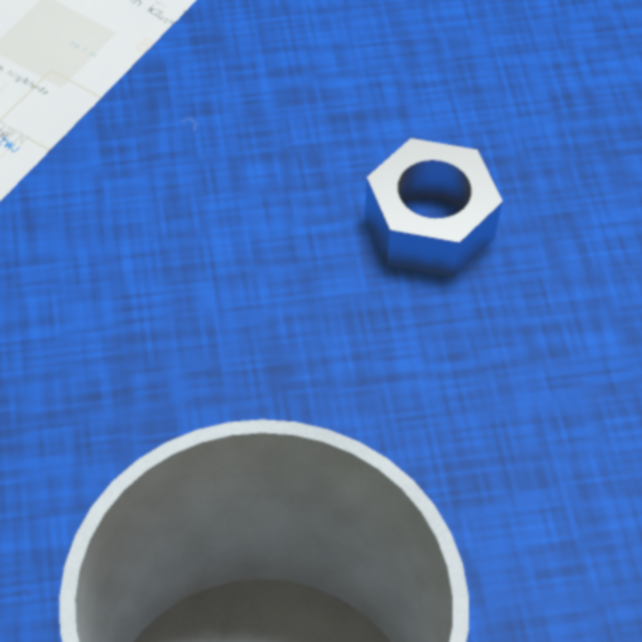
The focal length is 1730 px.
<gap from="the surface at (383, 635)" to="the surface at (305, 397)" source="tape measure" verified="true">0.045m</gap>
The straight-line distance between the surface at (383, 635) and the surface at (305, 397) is 0.045m.
